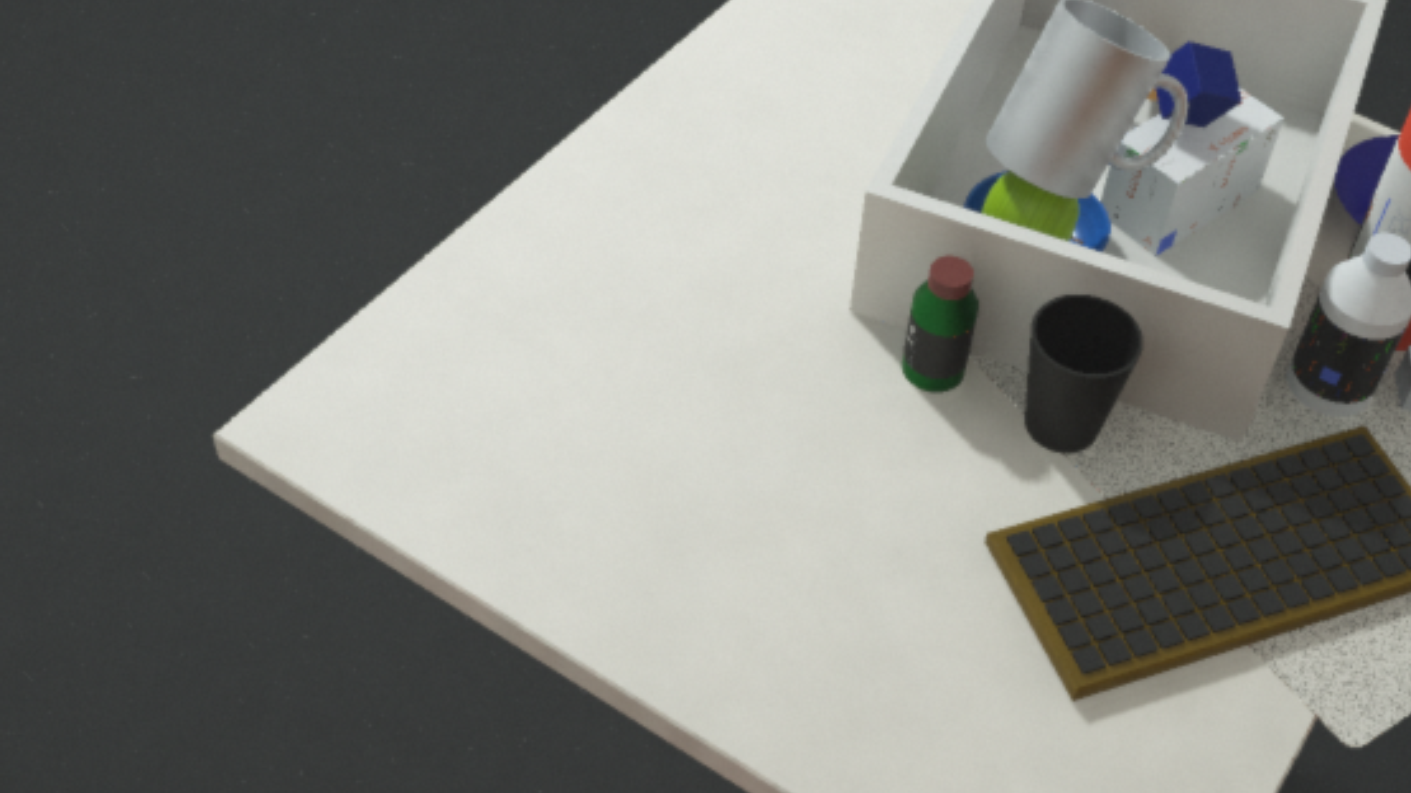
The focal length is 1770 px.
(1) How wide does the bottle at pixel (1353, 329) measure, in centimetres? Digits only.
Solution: 6.2
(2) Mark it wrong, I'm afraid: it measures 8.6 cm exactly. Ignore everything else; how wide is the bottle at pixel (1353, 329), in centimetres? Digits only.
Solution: 8.6
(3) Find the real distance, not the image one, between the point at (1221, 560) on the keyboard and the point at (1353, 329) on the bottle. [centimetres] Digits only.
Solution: 26.8
